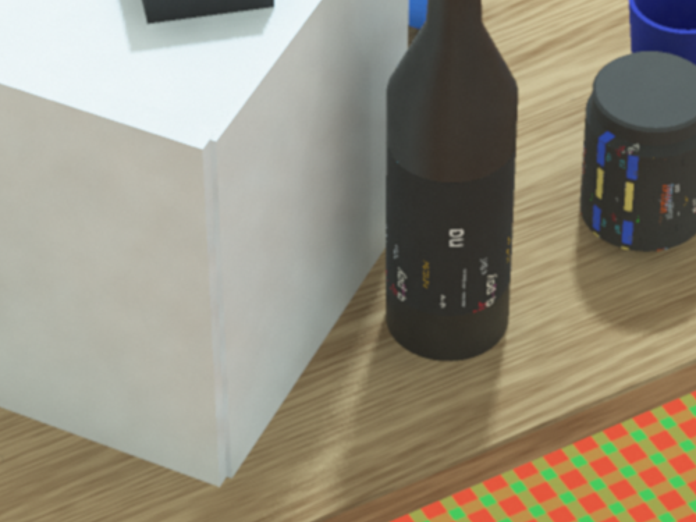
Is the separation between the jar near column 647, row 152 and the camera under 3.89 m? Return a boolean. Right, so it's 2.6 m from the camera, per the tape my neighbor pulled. True.
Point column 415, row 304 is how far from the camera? 2.56 m.
